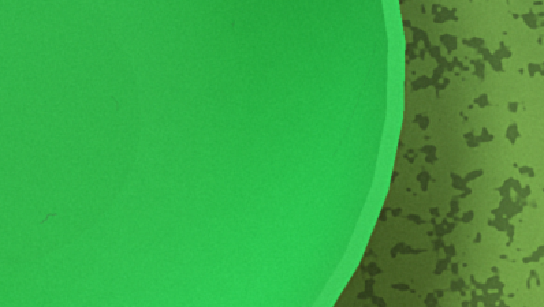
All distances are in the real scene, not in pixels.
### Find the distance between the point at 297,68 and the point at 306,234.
0.035 meters.

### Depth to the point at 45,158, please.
0.393 meters.

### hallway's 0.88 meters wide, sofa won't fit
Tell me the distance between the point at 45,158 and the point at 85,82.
0.018 meters.

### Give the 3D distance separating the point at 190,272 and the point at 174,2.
0.057 meters.

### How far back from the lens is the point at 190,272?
0.38 meters.

